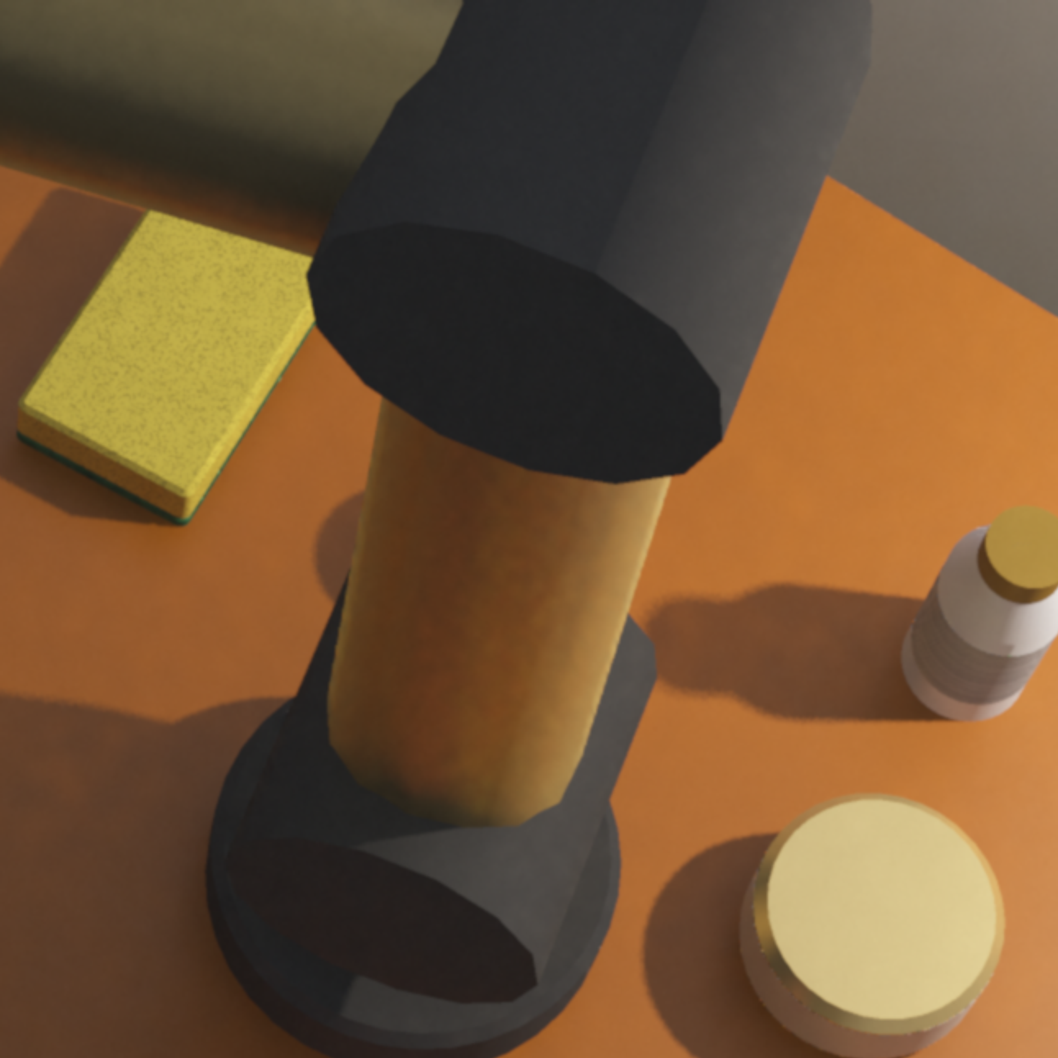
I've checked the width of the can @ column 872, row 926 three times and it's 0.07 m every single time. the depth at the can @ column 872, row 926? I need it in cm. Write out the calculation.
Real size = 7.0 cm (from the question)
Edges: (759, 868), (984, 986)
Size in the image = √((984 − 759)² + (986 − 868)²) = 254 px
Focal length ≈ 4390 px
Depth = focal length × real size ÷ size in the image = 4390 × 7.0 ÷ 254 = 121.0 cm
